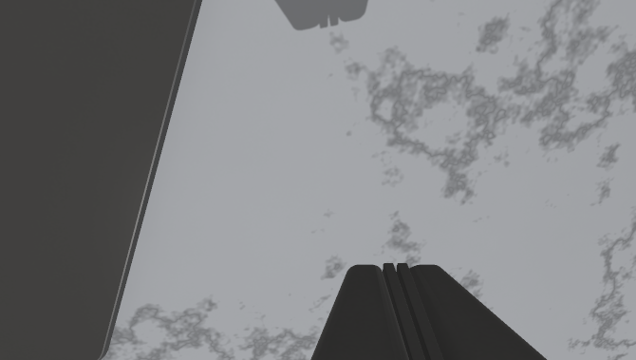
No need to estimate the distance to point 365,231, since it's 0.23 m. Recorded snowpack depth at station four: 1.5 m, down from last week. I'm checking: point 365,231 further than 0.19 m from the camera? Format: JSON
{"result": true}

